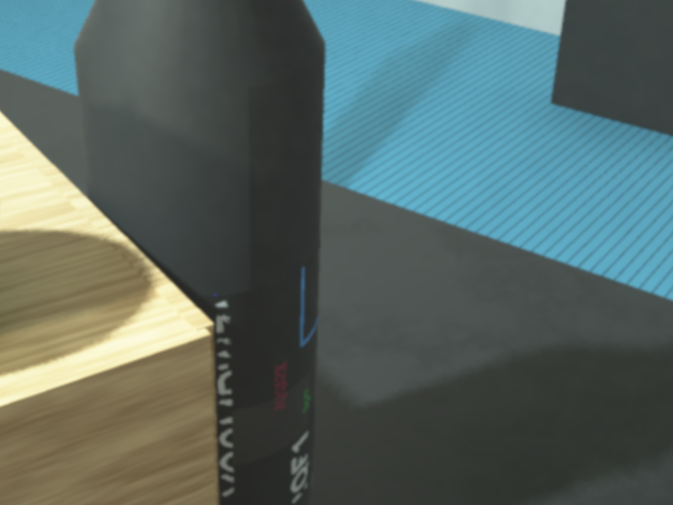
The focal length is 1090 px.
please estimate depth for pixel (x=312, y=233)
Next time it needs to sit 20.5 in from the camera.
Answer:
Approx. 16 in.
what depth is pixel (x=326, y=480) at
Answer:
Approx. 20.9 in.
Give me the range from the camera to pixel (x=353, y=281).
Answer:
Approx. 27.2 in.
